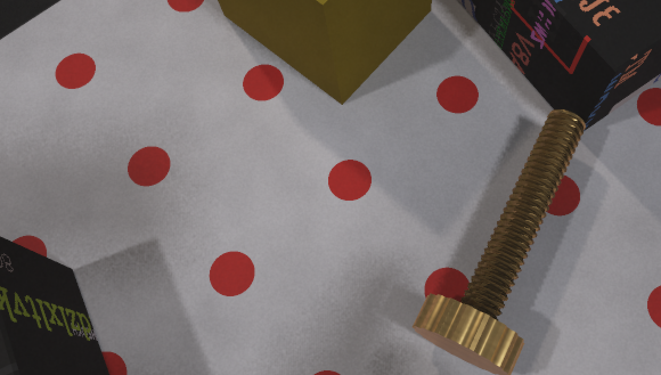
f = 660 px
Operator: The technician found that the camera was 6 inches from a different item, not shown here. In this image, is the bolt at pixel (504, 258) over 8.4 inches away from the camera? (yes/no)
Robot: no
